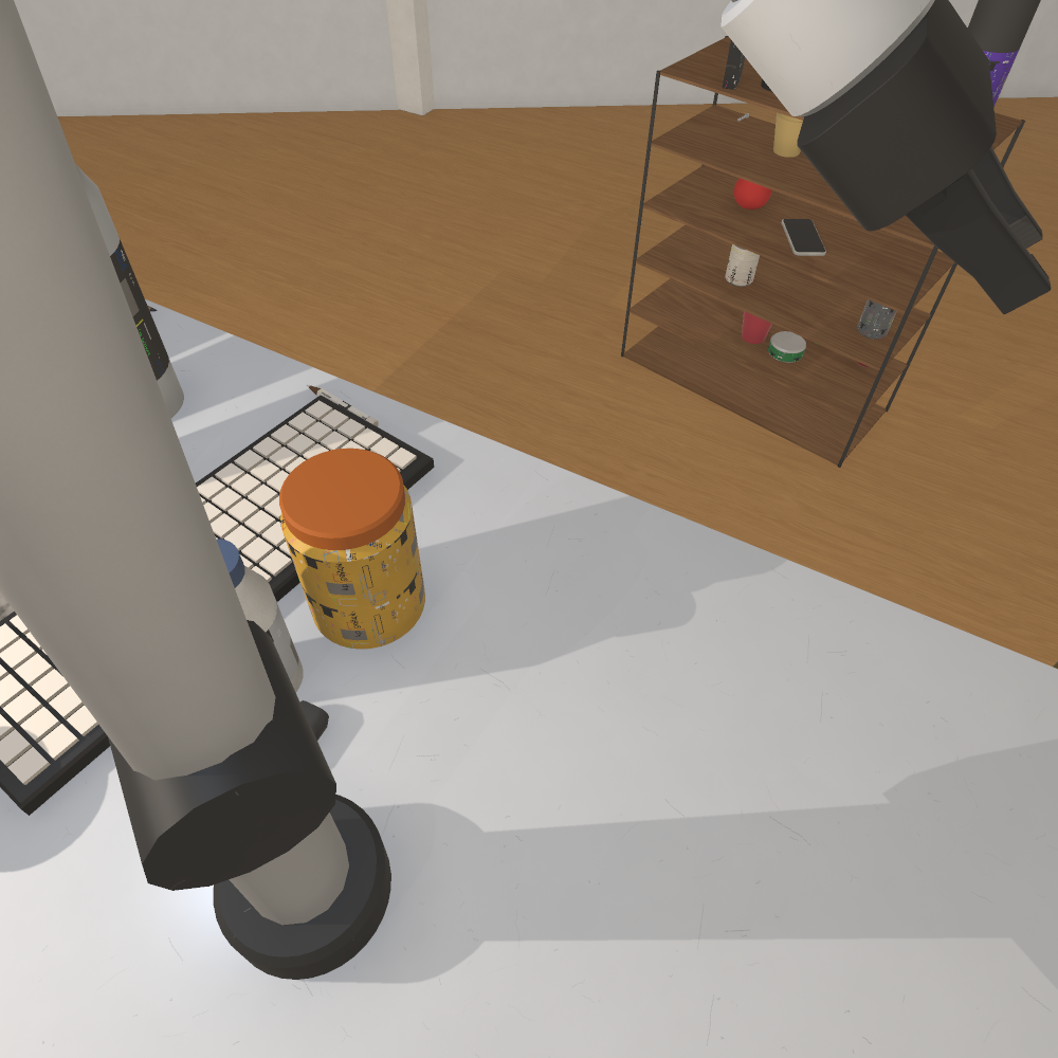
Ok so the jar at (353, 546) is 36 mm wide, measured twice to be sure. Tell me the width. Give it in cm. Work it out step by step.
Actual span: about 3.6 cm, as given
No estimate is needed, so the answer is 3.6 cm.
